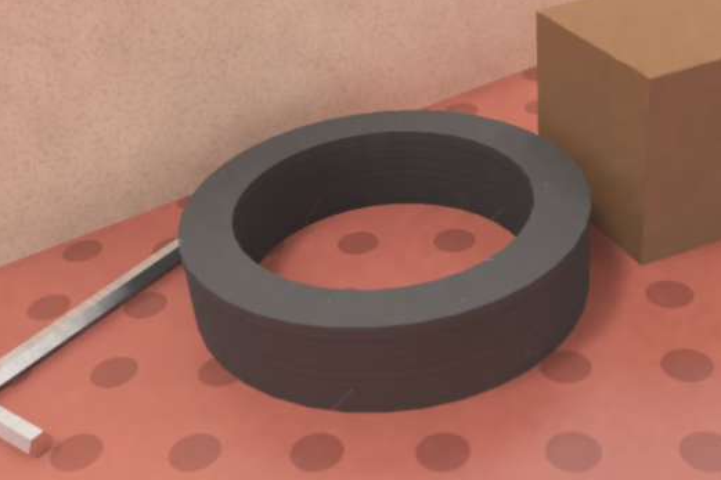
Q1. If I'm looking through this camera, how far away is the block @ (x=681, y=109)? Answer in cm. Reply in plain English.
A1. That's 24.6 cm.

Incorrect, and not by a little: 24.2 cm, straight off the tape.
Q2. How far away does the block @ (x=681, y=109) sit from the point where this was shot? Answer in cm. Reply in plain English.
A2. The depth is 24.2 cm.

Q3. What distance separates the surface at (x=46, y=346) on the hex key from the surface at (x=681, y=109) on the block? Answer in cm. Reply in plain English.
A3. 16.2 cm

